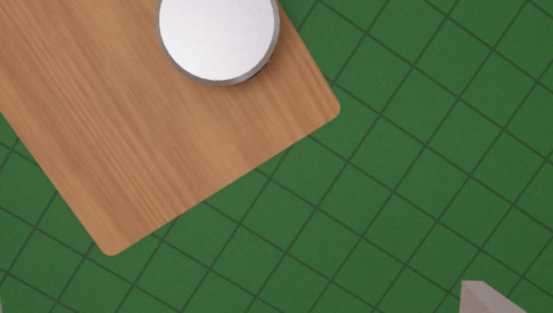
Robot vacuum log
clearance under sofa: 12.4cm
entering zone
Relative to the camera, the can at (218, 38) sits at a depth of 29.4cm.
